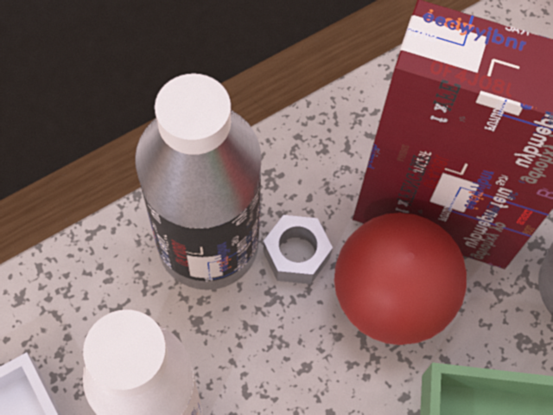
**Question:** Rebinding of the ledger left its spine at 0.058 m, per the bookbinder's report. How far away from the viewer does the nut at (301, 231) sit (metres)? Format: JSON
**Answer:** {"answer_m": 0.493}

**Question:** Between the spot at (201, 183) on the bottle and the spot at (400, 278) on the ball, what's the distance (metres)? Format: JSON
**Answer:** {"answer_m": 0.11}

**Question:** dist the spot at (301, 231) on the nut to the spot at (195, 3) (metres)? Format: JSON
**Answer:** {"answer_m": 0.611}

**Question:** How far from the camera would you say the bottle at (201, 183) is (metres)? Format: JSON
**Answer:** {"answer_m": 0.381}

